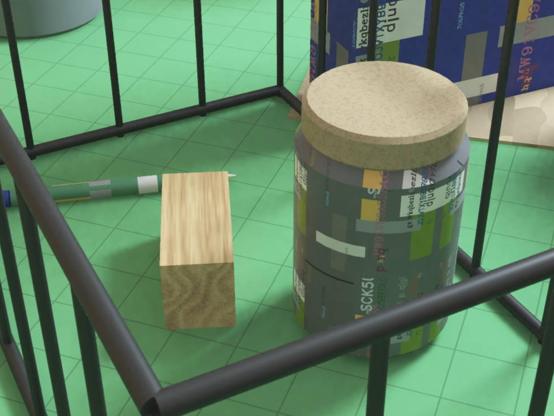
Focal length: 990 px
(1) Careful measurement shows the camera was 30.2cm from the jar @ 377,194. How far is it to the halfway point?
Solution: Going by the figure you gave, it's 15.1cm.
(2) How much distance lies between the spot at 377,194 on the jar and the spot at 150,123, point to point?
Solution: It comes to 19.5cm.
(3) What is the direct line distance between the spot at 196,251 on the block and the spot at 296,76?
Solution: I get 19.3cm.
